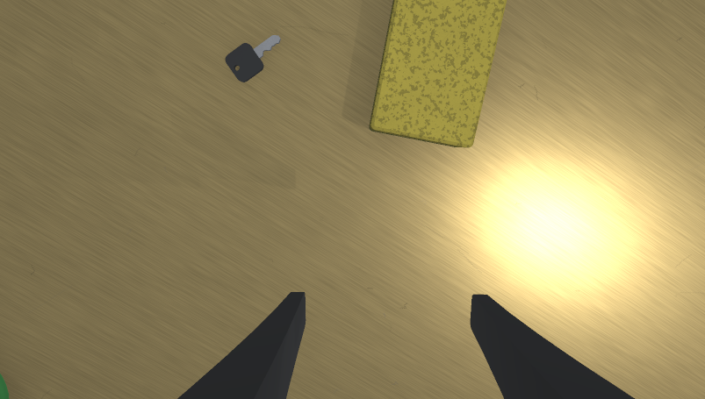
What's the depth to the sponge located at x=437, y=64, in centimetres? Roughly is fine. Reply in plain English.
The depth is 24 cm.

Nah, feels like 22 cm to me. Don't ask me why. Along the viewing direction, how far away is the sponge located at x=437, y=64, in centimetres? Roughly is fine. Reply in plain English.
Roughly 24 cm from the viewpoint.

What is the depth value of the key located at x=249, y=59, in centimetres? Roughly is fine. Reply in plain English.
27 cm or so.

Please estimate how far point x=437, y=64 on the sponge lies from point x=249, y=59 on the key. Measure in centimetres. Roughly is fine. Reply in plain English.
It's about 13 cm.

